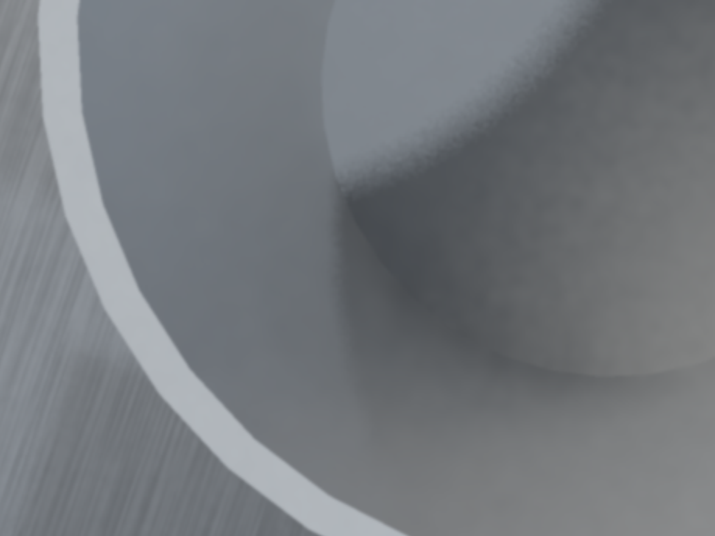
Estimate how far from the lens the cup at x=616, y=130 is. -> approximately 15.3 inches
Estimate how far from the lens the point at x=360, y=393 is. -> approximately 13.6 inches
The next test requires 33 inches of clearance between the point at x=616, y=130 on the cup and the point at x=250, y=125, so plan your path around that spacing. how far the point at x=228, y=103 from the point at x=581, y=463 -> approximately 1.7 inches
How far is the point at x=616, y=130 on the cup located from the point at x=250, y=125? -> approximately 1.7 inches
